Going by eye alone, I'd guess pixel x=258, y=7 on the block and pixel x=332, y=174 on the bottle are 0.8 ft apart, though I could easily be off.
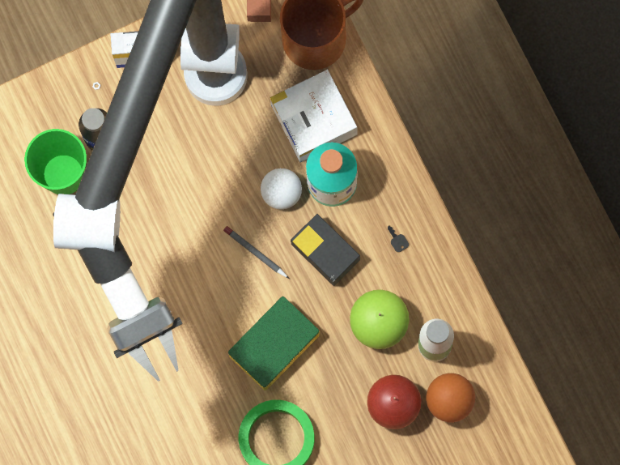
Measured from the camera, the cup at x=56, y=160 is 12 ft away.
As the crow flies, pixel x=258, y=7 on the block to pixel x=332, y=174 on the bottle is 1 ft.
